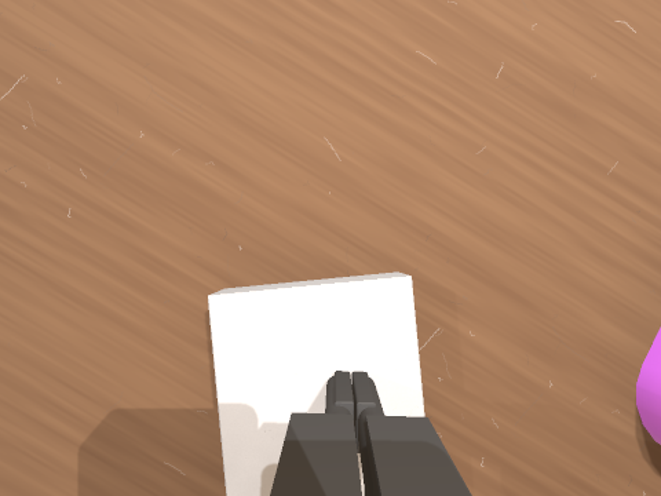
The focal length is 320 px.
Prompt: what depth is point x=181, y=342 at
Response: Around 187 mm

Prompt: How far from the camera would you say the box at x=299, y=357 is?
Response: Around 159 mm

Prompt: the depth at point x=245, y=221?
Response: Around 188 mm

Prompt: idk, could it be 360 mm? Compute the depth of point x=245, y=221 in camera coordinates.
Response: Around 188 mm

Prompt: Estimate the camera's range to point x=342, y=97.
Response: Around 190 mm

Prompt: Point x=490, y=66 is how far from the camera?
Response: Around 193 mm

